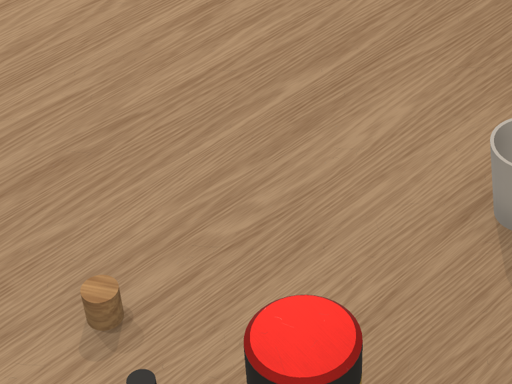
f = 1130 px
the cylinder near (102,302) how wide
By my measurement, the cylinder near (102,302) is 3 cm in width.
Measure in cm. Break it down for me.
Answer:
Physical span = 3.0 cm, as given
There's nothing to calculate: the width is 3.0 cm.
